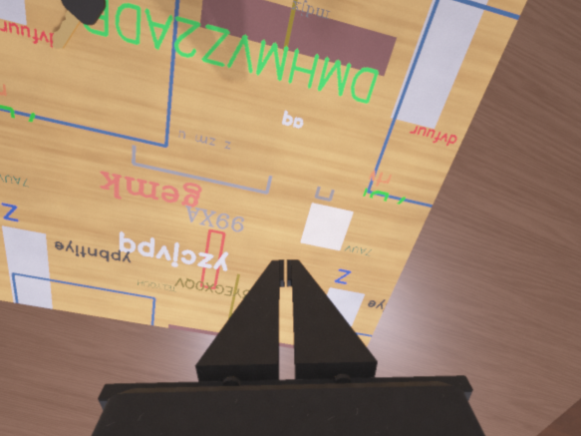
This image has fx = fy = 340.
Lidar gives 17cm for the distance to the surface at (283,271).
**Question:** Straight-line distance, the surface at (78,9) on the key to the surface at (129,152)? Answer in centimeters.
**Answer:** 8.8 centimetres

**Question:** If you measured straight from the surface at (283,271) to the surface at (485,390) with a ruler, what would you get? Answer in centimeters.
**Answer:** 33.2 centimetres

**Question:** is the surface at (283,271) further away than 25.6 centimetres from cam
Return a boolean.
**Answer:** false

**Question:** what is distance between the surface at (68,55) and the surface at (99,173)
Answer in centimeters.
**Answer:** 7.9 centimetres

